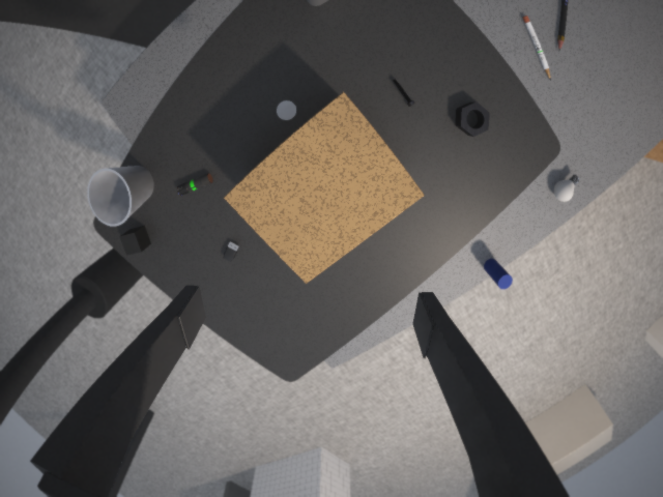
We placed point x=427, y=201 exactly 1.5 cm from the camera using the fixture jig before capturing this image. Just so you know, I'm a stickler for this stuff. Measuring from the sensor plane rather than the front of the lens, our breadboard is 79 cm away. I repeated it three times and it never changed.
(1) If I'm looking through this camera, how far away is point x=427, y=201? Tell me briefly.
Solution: 1.5 cm can't be right. It looks like about 41.2 cm.
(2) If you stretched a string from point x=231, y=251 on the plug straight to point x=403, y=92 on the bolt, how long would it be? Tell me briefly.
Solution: My estimate is 30.5 cm.
